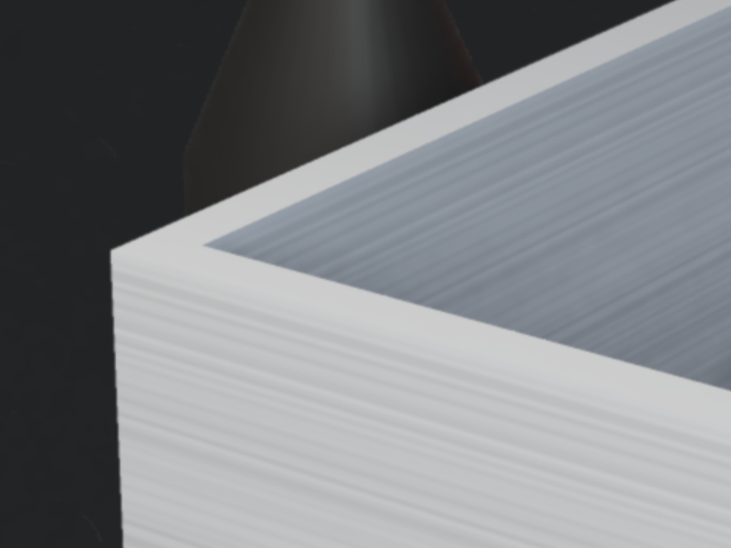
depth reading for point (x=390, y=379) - 28 in
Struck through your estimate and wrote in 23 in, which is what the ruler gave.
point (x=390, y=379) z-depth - 23 in
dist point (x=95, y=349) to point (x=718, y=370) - 68 in
